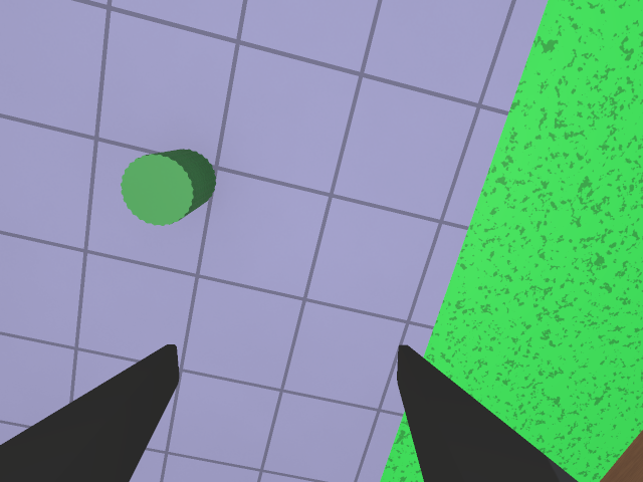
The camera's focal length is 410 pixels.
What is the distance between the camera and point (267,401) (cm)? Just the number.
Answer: 17.5
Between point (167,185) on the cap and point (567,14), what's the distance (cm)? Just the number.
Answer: 14.2
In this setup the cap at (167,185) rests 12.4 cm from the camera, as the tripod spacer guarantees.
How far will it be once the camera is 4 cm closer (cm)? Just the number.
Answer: 8.4
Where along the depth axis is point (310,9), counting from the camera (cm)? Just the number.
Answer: 13.8
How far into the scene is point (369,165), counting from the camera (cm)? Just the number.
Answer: 15.2
